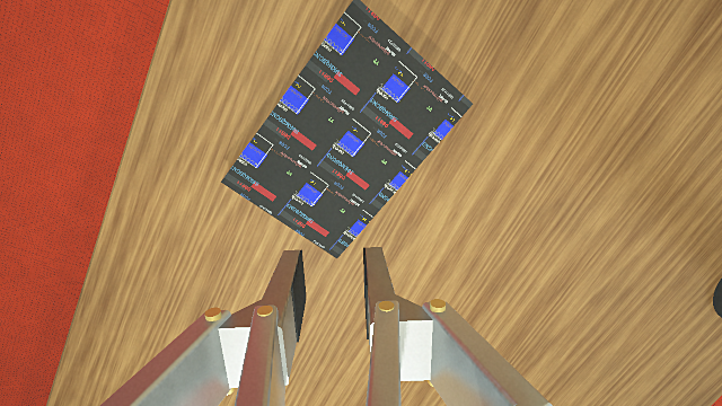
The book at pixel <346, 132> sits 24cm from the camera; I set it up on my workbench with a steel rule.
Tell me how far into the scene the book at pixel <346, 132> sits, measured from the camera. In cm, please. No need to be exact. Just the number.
24
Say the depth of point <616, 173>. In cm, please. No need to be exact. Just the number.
28
